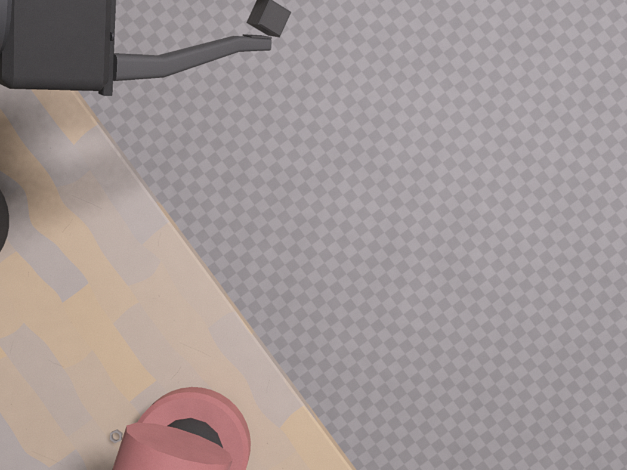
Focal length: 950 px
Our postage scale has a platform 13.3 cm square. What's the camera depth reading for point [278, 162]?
162.9 cm

